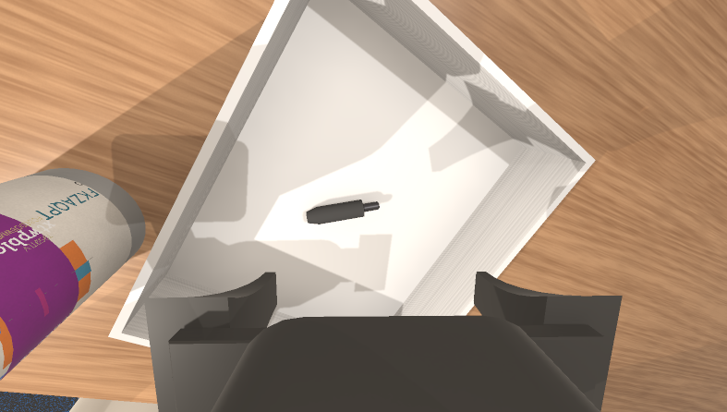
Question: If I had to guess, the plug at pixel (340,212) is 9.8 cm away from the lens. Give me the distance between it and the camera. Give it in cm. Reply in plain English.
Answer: The depth of the plug at pixel (340,212) is 17.6 cm.

